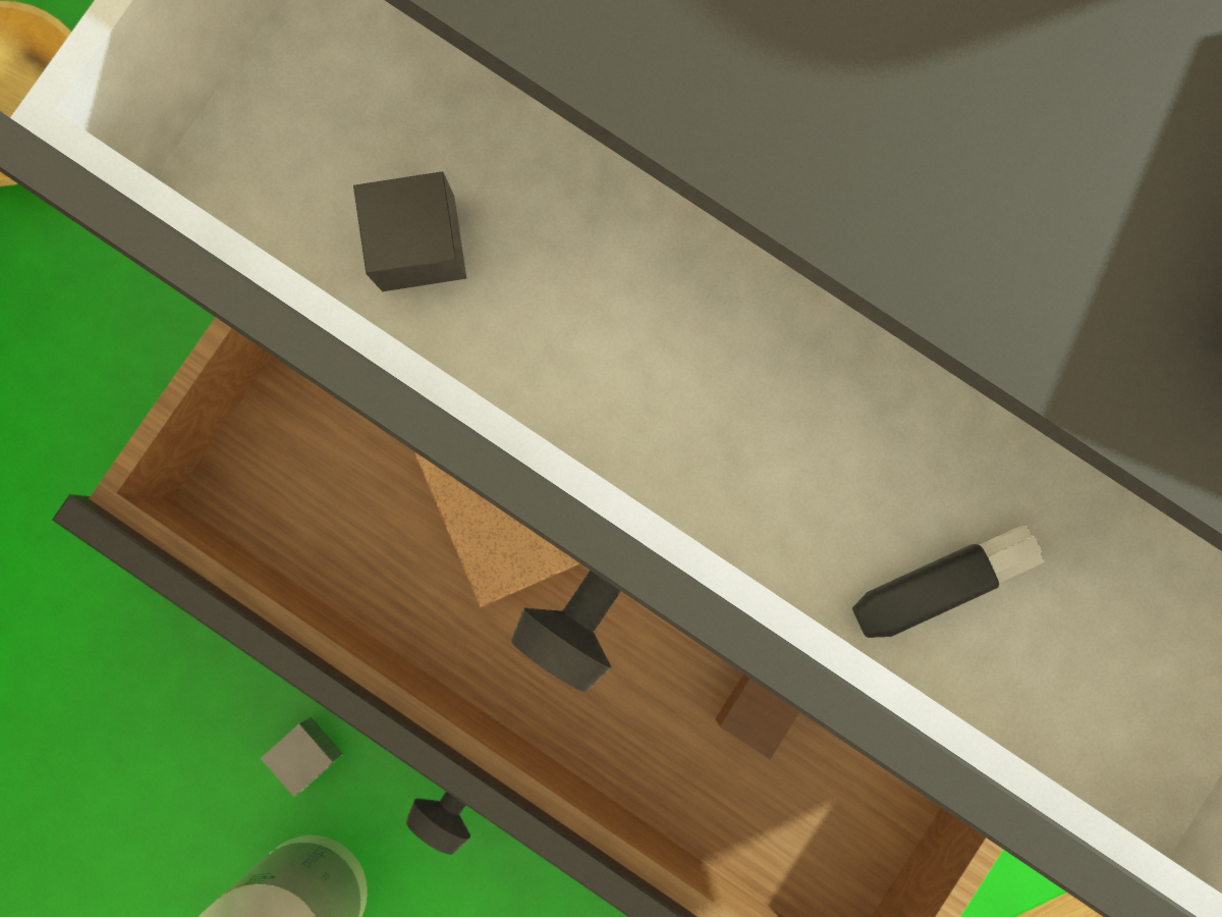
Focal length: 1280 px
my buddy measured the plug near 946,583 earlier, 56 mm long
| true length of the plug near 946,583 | 56 mm |
